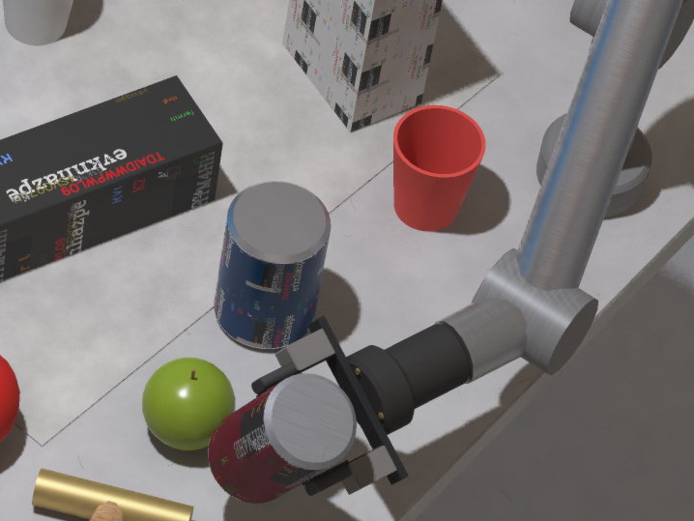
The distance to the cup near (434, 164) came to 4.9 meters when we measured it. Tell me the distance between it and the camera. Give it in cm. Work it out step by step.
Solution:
Distance ~ 490.0 cm (as stated)
There's nothing to calculate: the depth is 490.0 cm.
